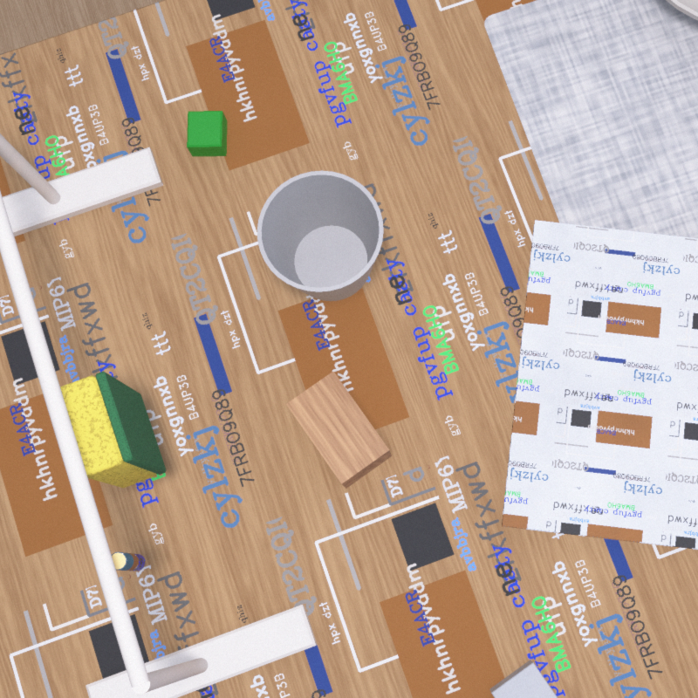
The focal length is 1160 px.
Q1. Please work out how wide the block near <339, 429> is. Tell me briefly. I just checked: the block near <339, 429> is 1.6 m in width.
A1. It looks closer to 1.6 inches, so I'd double-check that 1.6 m.

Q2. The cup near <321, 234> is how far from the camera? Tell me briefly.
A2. The camera is 34.9 inches from the cup near <321, 234>.

